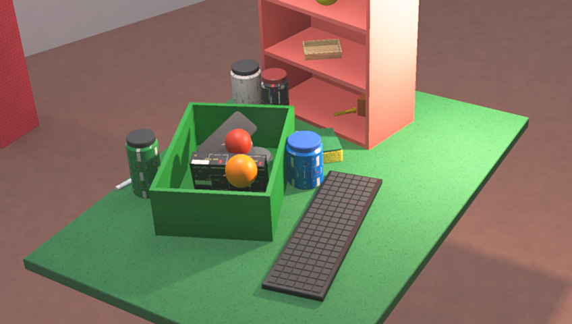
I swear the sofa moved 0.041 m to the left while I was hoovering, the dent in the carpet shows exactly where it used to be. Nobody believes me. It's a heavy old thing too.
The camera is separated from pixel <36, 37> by 4.8 m.
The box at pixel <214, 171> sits 2.1 m from the camera.
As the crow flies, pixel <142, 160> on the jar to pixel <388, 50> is 0.6 m.
